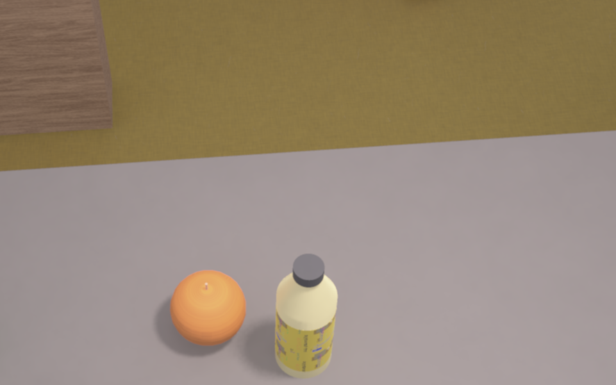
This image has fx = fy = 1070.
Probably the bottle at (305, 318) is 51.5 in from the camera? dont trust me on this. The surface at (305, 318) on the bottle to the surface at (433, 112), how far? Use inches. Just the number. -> 62.6
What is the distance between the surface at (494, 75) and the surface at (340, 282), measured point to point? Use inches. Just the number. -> 61
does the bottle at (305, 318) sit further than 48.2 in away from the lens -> No
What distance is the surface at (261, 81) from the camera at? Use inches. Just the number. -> 102.4
